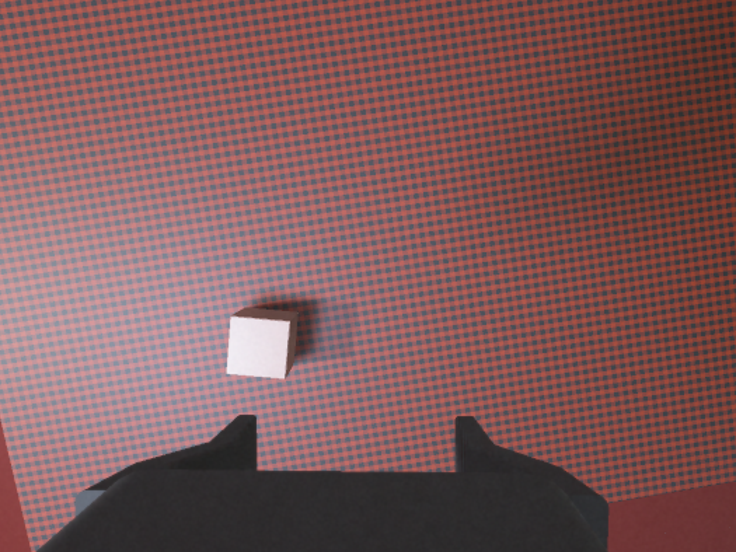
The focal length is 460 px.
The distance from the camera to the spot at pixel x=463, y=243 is 41.9cm.
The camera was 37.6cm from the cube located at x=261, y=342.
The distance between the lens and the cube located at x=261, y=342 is 37.6cm.
